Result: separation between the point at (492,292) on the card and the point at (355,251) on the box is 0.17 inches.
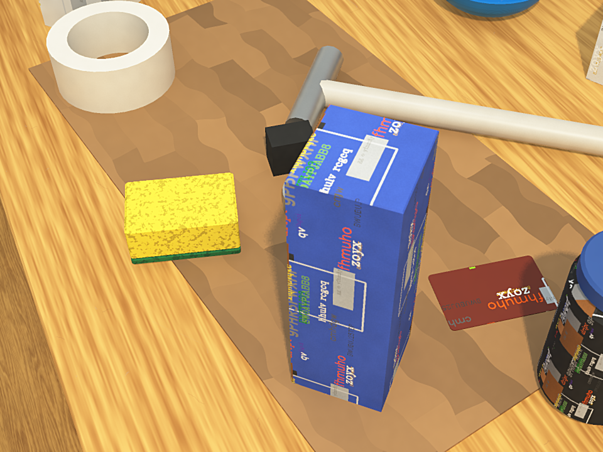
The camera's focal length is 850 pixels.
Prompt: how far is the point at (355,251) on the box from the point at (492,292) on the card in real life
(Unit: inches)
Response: That 0.17 inches doesn't fit this picture. I'd estimate 8 inches.

